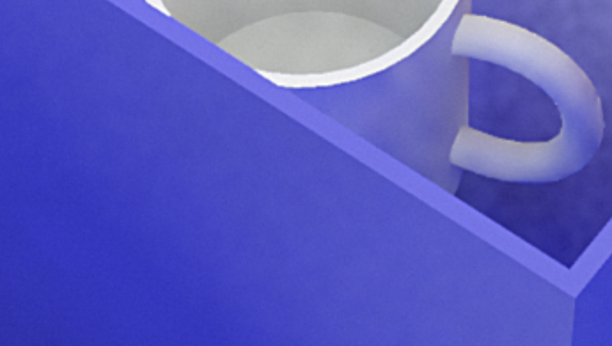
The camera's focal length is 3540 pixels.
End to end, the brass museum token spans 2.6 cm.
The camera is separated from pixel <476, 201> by 89.4 cm.
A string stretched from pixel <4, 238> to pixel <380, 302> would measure 13.8 cm.
